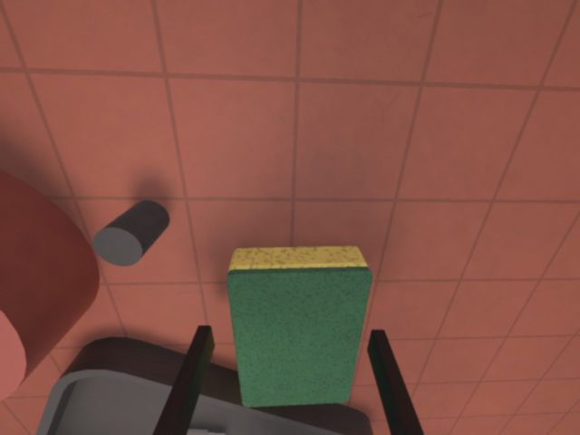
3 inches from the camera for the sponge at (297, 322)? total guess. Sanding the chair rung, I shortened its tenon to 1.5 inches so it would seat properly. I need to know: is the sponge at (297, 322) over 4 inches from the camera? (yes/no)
Yes
